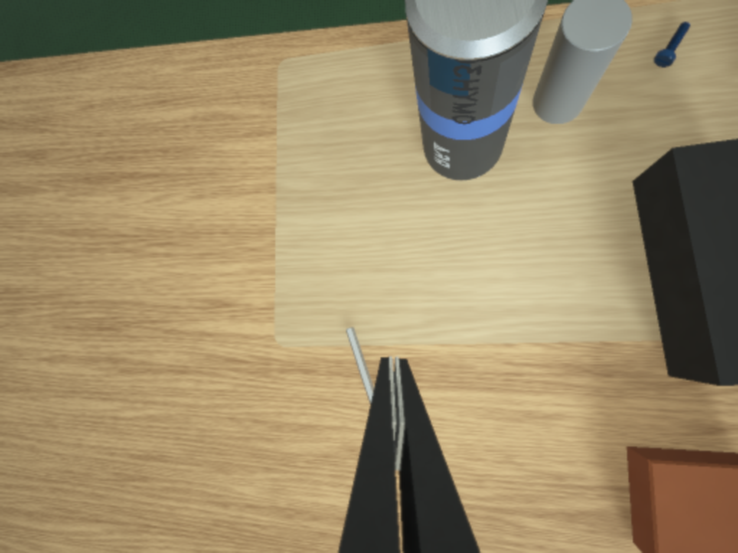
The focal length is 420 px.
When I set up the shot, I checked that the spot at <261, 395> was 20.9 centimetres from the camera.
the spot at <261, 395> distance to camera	20.9 centimetres.
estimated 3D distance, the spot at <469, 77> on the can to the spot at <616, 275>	11.9 centimetres.
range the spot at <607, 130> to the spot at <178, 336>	23.8 centimetres.
